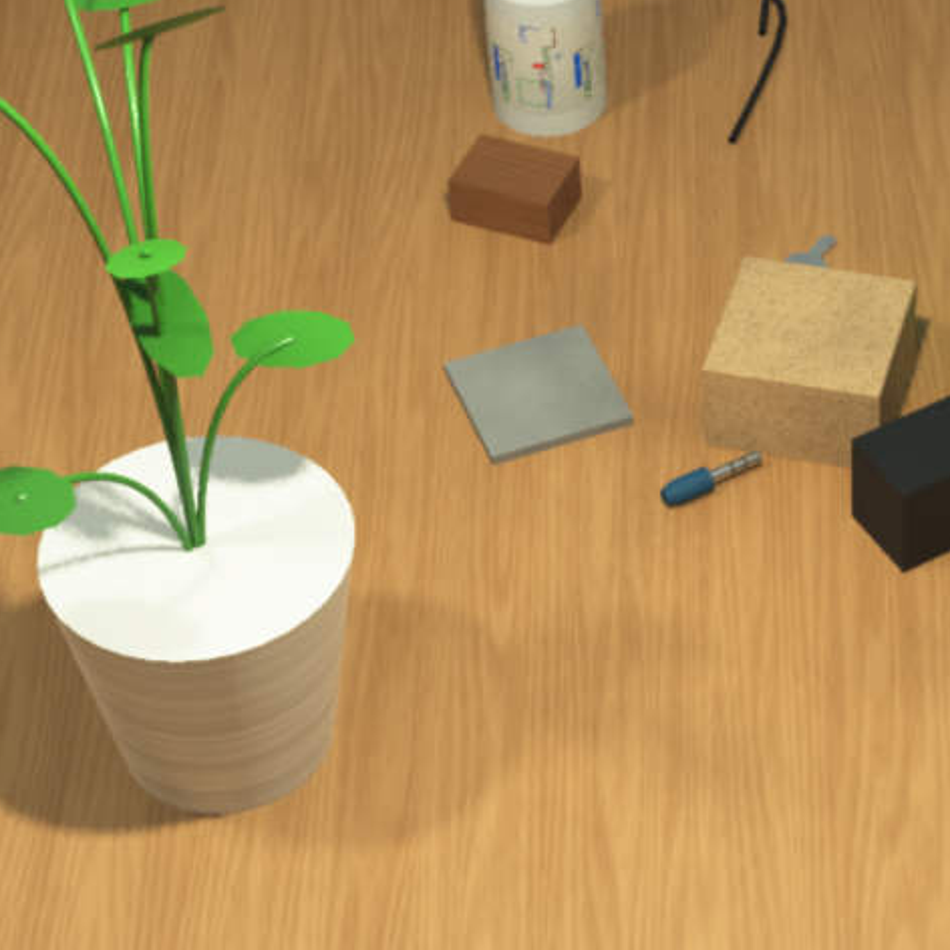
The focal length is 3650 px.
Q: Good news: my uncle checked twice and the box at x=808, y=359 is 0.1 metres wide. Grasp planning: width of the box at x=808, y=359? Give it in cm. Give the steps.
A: Real size ≈ 10.0 cm (as stated)
Answer: 10.0 cm
